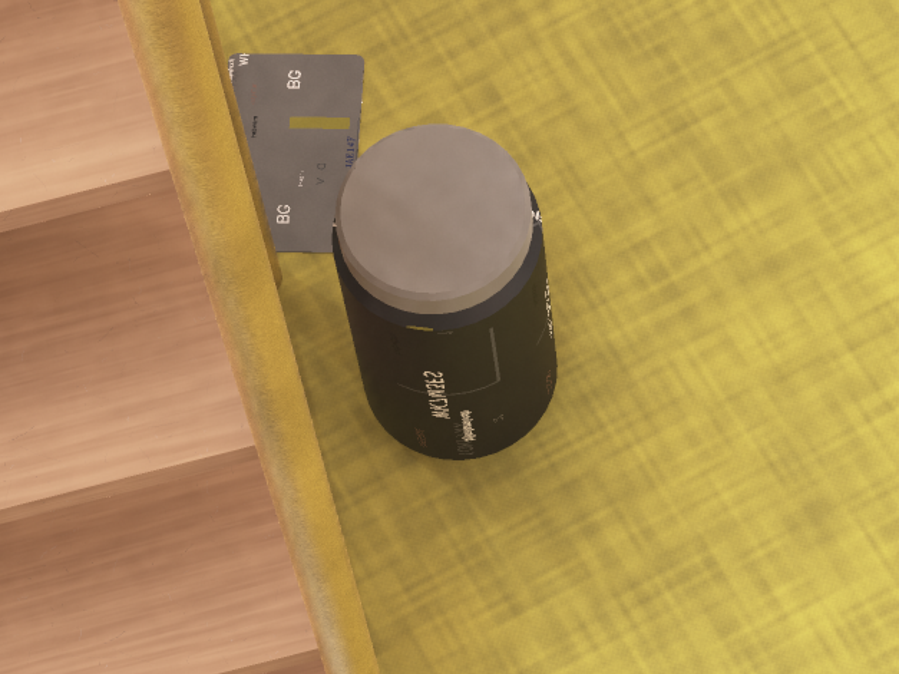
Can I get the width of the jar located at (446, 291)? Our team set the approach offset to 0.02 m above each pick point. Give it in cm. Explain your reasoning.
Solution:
Distance ≈ 129.2 cm
Edge pixels: (346, 306), (546, 277)
Span in pixels = √((546 - 346)² + (306 - 277)²) = 202 px
Focal length ≈ 3710 px
Physical span = distance × span in pixels / focal length = 129.2 × 202 / 3710 = 7.0 cm
